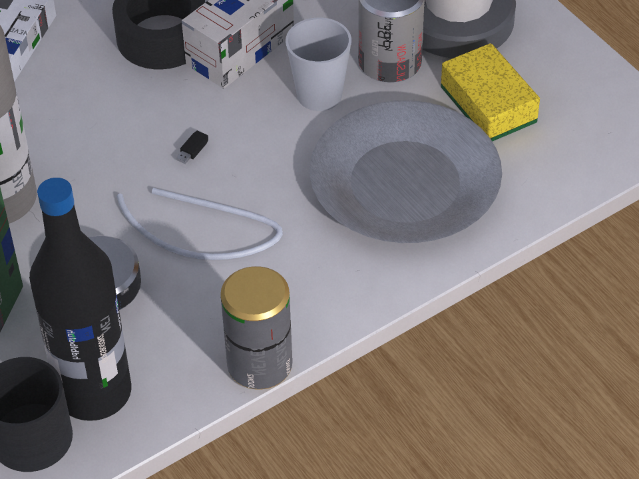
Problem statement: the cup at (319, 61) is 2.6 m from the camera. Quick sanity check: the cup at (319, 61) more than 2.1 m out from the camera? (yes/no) yes
